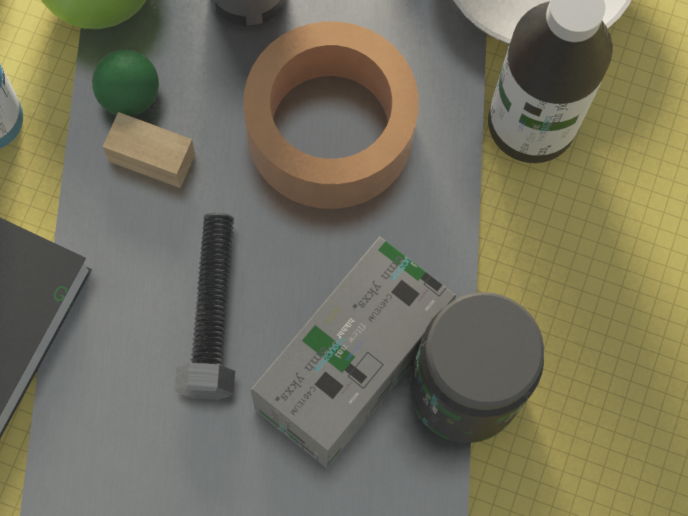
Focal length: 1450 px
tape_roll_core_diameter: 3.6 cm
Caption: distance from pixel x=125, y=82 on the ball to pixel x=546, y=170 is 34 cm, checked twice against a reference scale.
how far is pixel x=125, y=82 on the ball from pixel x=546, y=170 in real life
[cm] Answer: 34 cm.
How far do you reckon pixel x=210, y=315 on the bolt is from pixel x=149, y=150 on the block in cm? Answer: Approximately 14.1 cm.
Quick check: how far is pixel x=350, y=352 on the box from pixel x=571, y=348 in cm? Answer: Approximately 19.2 cm.
